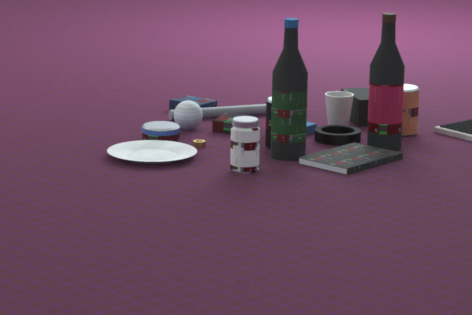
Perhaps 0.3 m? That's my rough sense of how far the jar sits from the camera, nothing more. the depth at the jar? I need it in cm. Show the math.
Physical size ≈ 5.9 cm
Edge pixels: (230, 144), (259, 145)
Apparent size = √((259 - 230)² + (145 - 144)²) = 29 px
Focal length ≈ 1610 px
Depth = focal length · physical size / apparent size = 1610 · 5.9 / 29 = 327.6 cm
